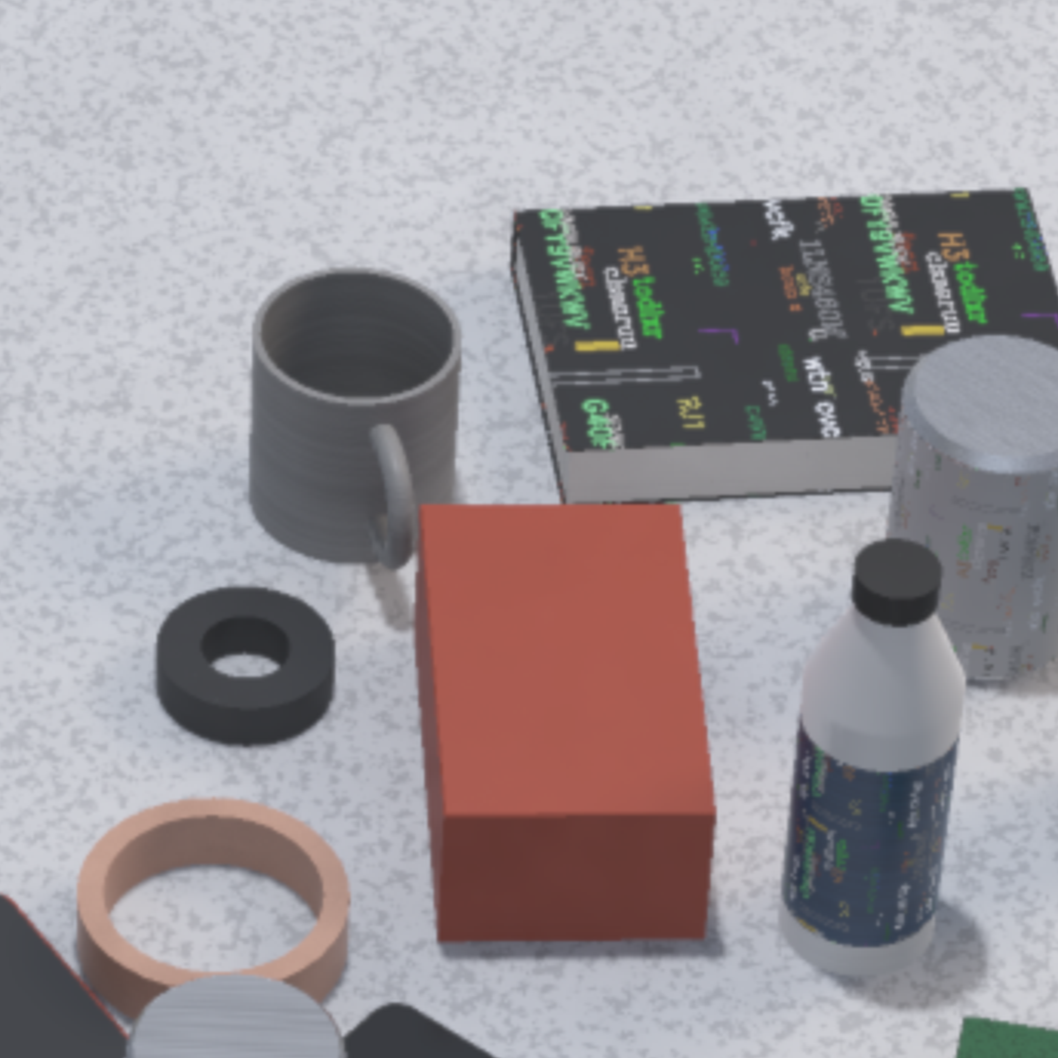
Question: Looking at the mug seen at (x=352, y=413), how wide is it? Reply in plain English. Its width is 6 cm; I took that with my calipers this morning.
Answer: 6 cm wide.

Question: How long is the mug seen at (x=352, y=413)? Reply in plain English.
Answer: It's 9 cm long.

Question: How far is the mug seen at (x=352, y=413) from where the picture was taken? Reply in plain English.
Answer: 196 cm.

